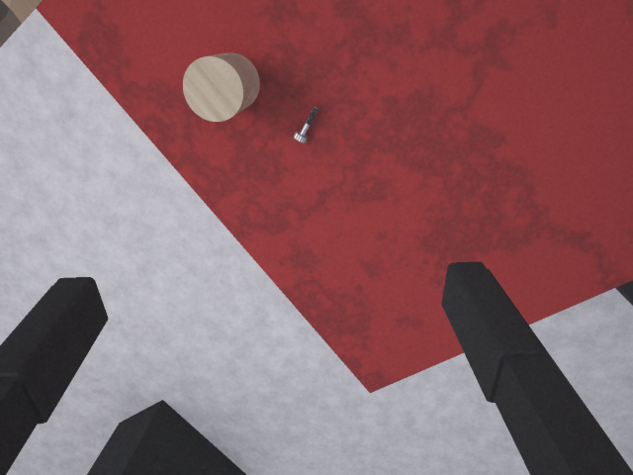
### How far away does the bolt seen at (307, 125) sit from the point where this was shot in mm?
I'd say 363 millimeters.

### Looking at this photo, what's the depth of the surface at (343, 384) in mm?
It's roughly 1580 millimeters from the lens.

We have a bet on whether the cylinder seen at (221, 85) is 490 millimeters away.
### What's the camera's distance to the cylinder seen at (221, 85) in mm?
It's 310 millimeters away.

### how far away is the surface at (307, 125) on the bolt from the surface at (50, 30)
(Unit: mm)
I'd say 1129 millimeters.

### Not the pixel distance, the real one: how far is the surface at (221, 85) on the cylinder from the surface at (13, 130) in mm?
approx 1287 millimeters

